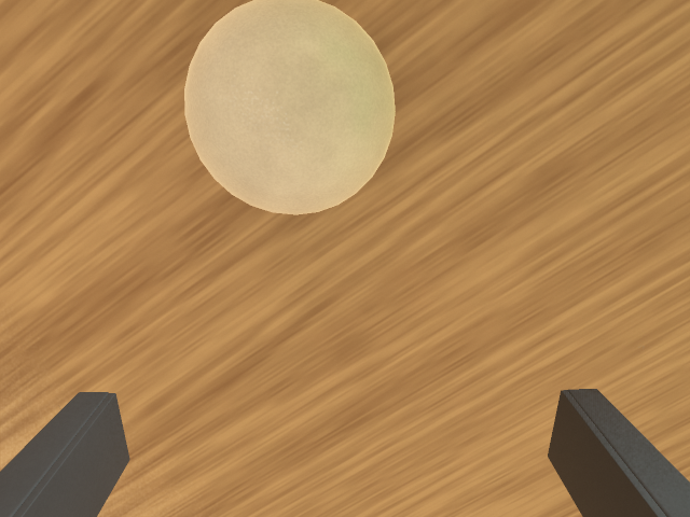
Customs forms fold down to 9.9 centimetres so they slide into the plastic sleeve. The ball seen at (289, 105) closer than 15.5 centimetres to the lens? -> Yes
